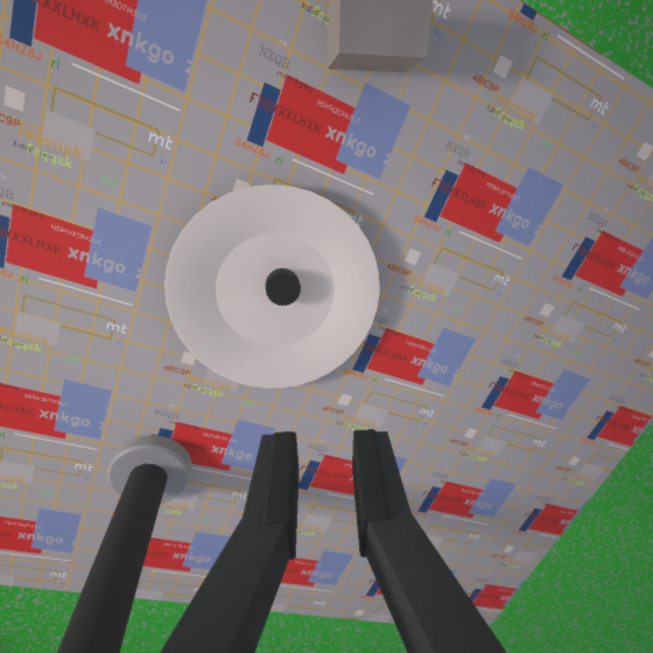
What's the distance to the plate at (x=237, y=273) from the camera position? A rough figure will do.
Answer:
Somewhere near 0.4 metres.
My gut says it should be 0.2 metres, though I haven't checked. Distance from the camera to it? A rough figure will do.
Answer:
Its depth is about 0.4 metres.
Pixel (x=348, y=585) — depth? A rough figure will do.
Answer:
0.62 metres.
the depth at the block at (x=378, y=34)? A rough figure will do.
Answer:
The block at (x=378, y=34) sits about 0.29 metres away.
